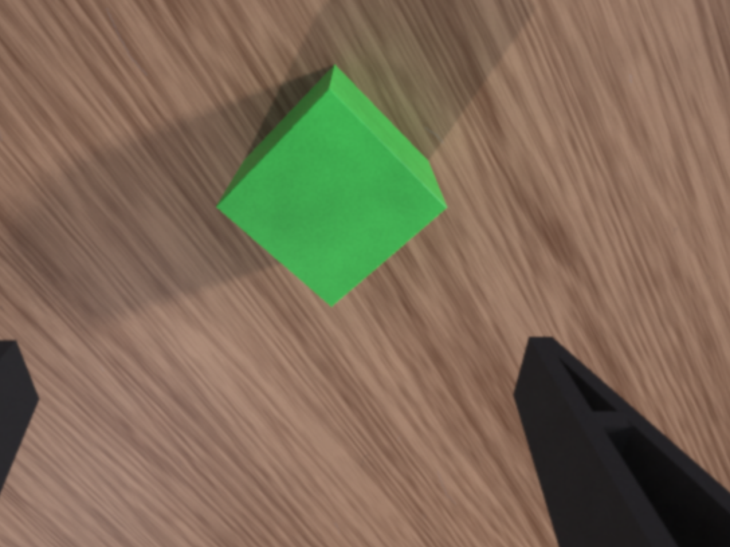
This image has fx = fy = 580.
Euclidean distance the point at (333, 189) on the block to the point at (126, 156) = 9.1 cm
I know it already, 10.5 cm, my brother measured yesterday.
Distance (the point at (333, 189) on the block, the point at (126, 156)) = 10.5 cm
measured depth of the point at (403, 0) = 21.4 cm
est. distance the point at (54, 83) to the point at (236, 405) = 17.4 cm
